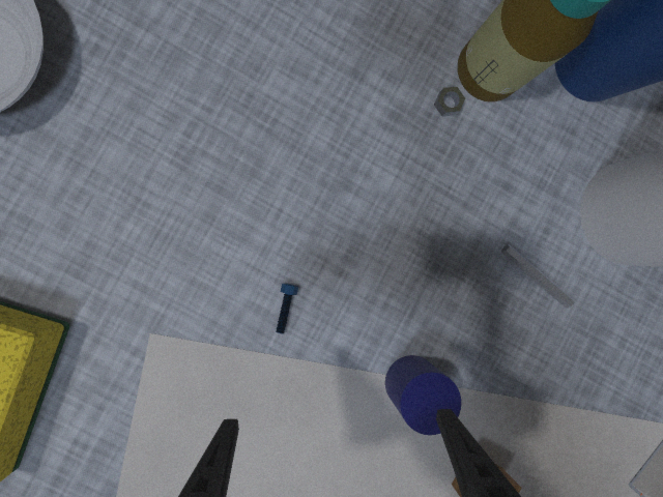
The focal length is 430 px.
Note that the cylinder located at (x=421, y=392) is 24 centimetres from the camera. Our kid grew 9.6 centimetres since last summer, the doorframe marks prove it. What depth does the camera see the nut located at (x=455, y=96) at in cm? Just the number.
28.1

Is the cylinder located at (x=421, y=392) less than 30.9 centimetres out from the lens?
Yes.

